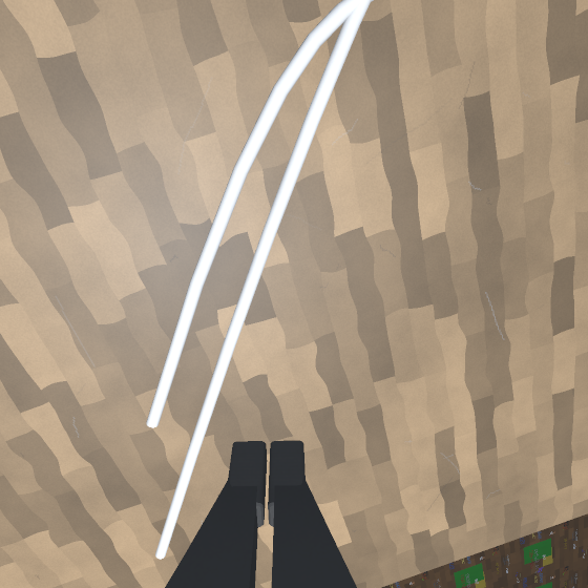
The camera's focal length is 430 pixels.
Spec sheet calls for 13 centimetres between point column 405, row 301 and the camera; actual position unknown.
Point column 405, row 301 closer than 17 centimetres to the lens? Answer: no
